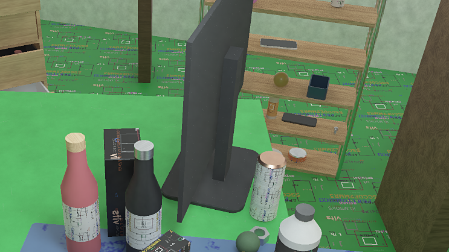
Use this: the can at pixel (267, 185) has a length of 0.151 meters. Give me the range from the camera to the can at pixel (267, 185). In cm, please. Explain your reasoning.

Real size = 15.1 cm (as stated)
Edge pixels: (260, 221), (273, 151)
Apparent size = √((273 - 260)² + (221 - 151)²) = 71 px
Focal length ≈ 570 px
Depth = focal length · real size / apparent size = 570 · 15.1 / 71 = 121.2 cm
